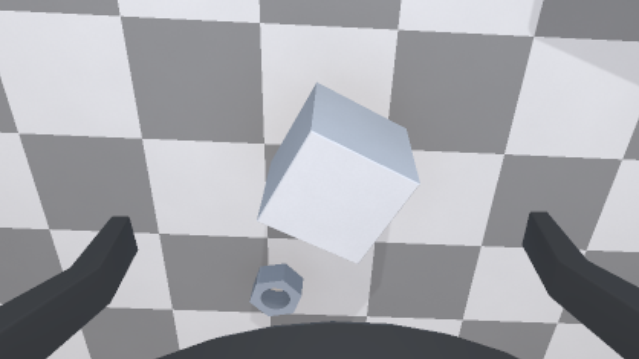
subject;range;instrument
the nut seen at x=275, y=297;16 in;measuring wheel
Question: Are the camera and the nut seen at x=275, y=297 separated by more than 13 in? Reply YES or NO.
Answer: YES

